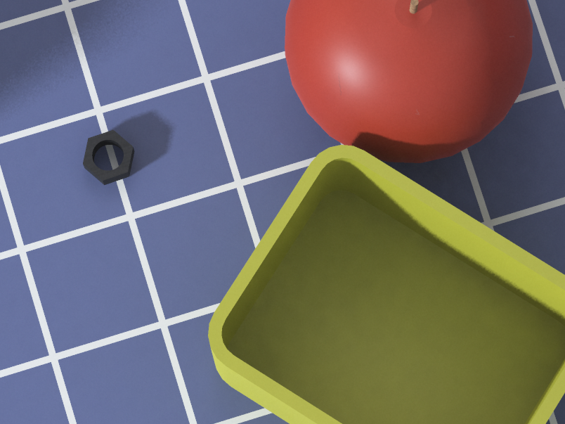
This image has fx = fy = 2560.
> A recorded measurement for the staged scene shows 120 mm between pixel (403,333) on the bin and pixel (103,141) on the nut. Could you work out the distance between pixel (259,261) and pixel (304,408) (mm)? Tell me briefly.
Straight-line distance, pixel (259,261) to pixel (304,408): 48 mm.
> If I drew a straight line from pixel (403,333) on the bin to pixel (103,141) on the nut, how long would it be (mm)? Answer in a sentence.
The distance from pixel (403,333) on the bin to pixel (103,141) on the nut is 120 mm.
